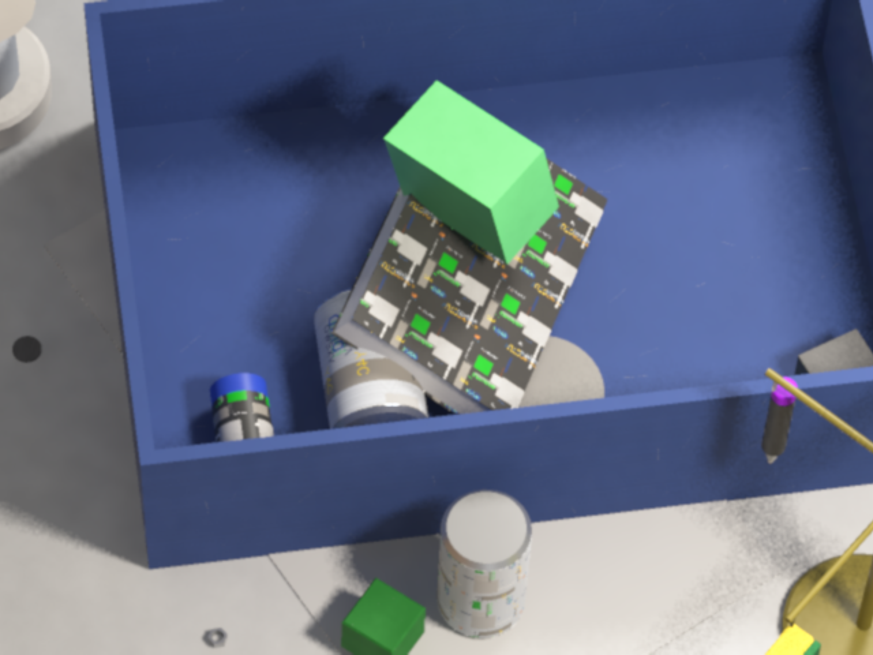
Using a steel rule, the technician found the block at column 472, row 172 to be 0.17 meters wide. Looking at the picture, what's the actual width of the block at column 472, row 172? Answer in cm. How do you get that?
Actual size: about 17.0 cm (from the question)
No estimate is needed, so the answer is 17.0 cm.
